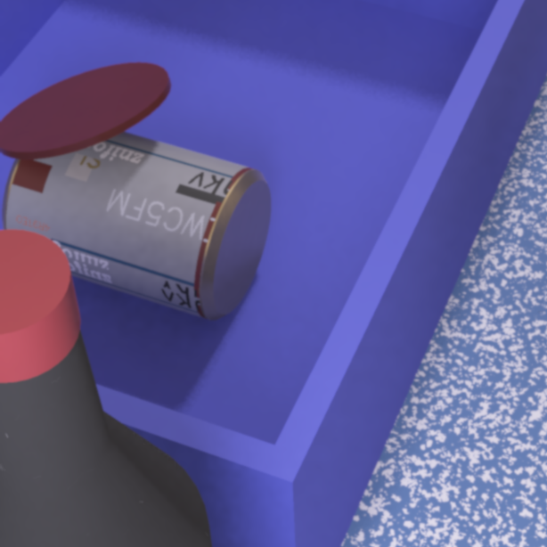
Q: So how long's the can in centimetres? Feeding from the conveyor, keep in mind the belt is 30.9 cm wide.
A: 12.6 cm.
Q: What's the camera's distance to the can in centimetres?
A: 63 cm.
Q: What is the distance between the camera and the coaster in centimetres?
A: 65.1 cm.
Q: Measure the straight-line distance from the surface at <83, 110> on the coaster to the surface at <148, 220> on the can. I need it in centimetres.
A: 6.4 cm.
